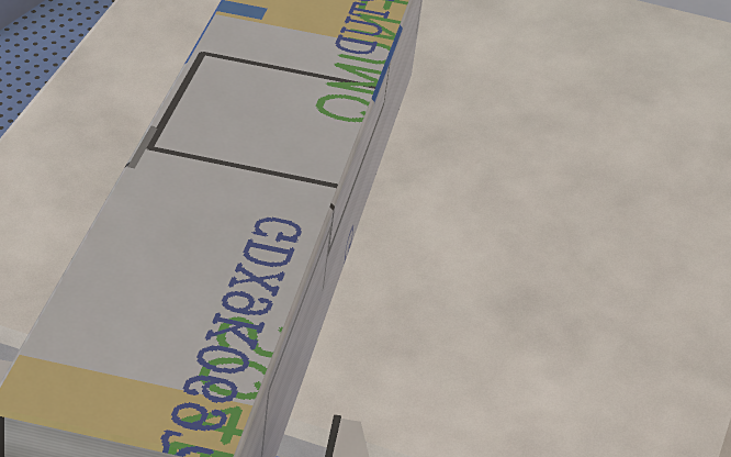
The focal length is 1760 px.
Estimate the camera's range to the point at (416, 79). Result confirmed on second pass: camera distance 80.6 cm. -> 80.6 cm
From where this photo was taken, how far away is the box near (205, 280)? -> 24.4 cm
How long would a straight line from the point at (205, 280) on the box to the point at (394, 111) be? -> 9.4 cm
